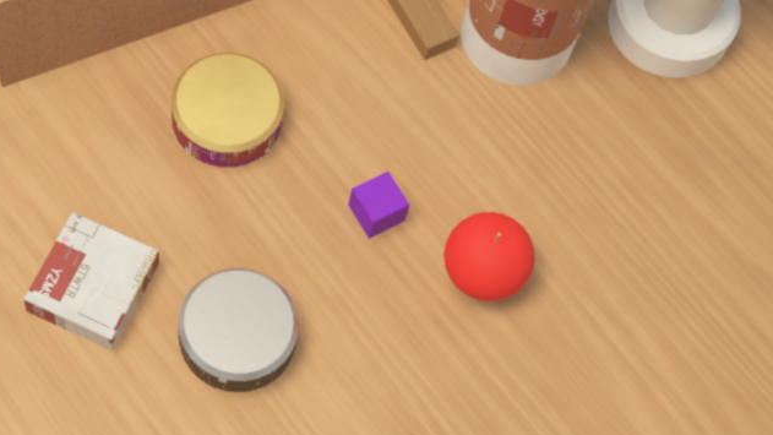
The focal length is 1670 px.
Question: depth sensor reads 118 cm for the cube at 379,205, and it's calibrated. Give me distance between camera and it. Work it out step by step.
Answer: Distance = 118.0 cm (as stated)
So the depth is 118.0 cm.
